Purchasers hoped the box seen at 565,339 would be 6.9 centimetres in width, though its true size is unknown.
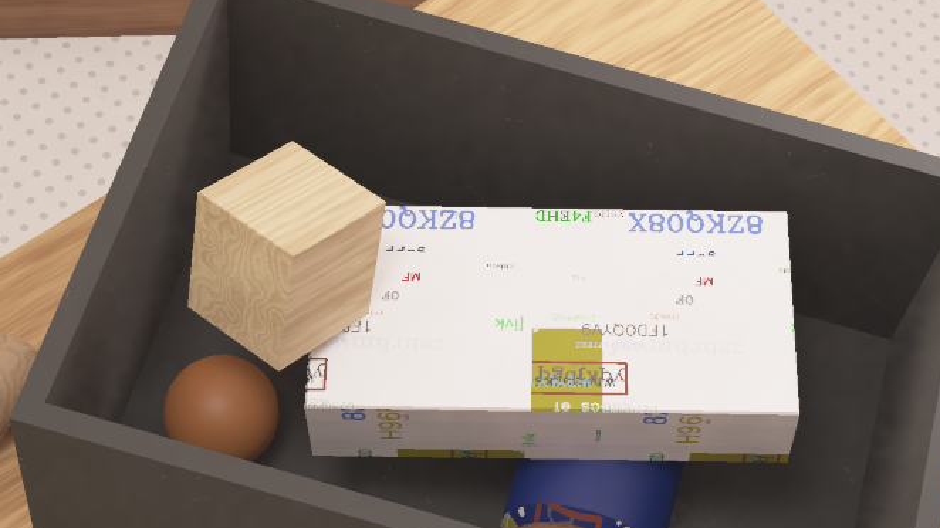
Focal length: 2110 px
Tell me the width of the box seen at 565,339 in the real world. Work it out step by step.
Distance from the camera ≈ 75.7 cm
Endpoints: (551, 457), (555, 209)
Apparent size = √((555 − 551)² + (457 − 209)²) = 248 px
Physical size = distance from the camera × apparent size / focal length = 75.7 × 248 / 2110 = 8.9 cm
